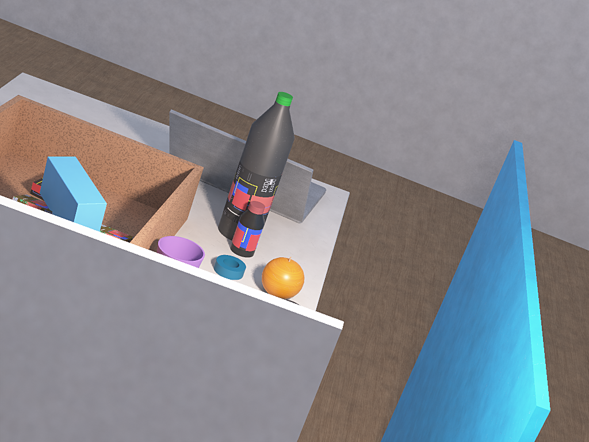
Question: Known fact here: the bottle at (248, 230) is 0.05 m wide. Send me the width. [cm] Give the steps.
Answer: Physical size ≈ 5.0 cm (given)
Answer: 5.0 cm
